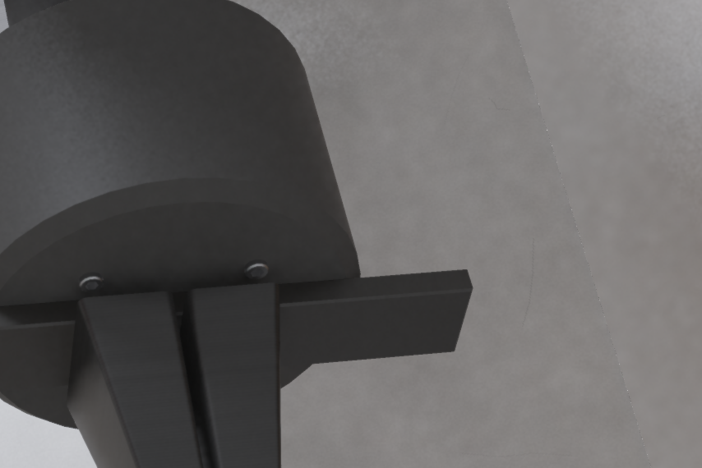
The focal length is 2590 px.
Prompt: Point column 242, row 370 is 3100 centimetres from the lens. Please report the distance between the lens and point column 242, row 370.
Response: I think there's been a mix-up: it looks like 51.1 centimetres, not 3100 centimetres.

